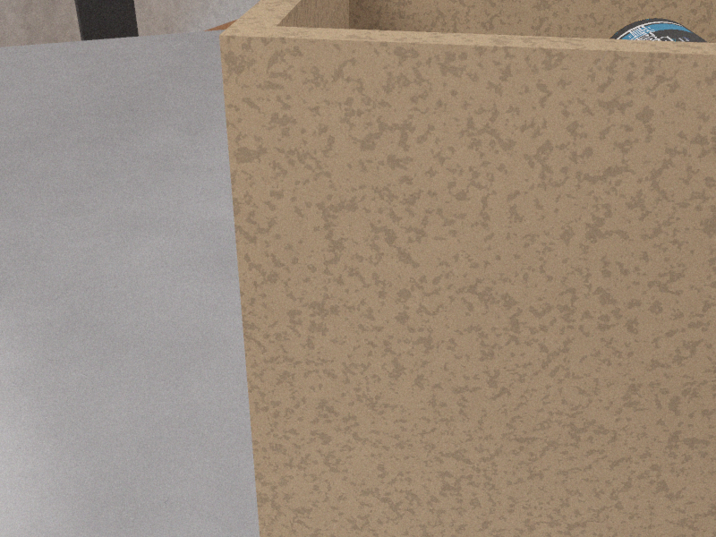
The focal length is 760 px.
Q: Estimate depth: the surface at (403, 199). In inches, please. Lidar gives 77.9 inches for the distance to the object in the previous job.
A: Approximately 9.5 inches.
